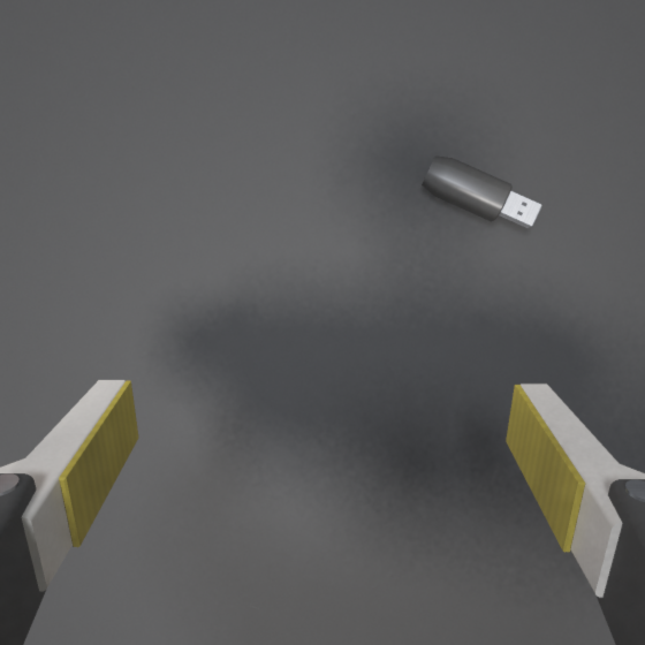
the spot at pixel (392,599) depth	20.1 centimeters.
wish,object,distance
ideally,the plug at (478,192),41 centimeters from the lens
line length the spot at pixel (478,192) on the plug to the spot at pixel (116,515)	17.3 centimeters.
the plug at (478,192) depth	19.1 centimeters.
